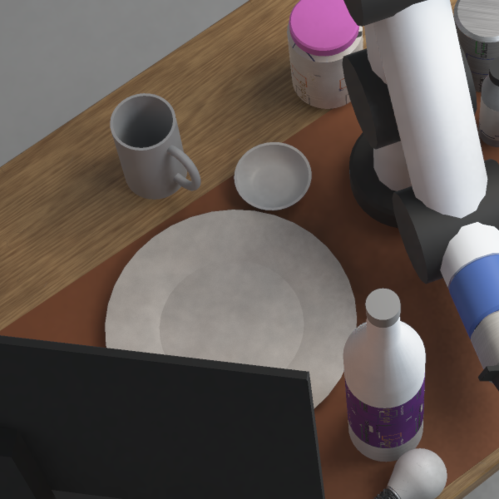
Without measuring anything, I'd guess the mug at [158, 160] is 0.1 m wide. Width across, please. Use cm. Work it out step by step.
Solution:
Distance from the camera ≈ 184.5 cm
Edges: (119, 156), (179, 138)
Span in the image = sqrt((179 - 119)^2 + (156 - 138)^2) = 63 px
Focal length ≈ 1760 px
Real span = distance from the camera * span in the image / focal length = 184.5 * 63 / 1760 = 6.6 cm
